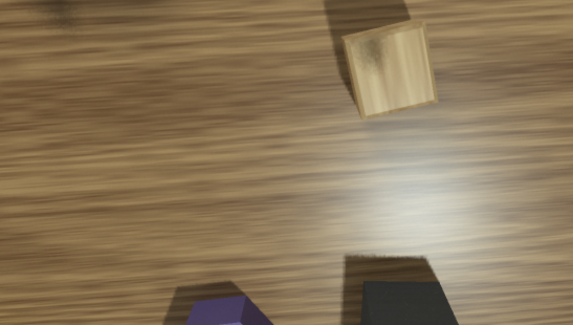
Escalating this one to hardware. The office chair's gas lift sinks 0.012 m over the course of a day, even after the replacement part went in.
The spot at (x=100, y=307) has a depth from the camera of 0.228 m.
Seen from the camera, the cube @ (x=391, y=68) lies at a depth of 0.167 m.
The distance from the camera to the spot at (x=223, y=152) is 0.205 m.
